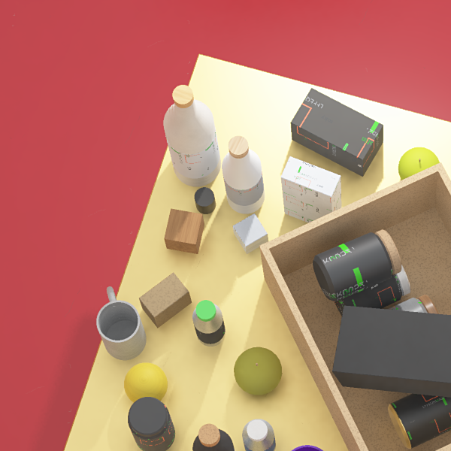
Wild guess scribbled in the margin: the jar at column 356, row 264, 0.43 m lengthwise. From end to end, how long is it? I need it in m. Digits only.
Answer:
0.13
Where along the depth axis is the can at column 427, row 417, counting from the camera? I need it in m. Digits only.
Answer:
3.37
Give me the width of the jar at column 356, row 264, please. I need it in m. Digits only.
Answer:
0.07
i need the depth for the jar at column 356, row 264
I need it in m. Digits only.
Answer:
3.35
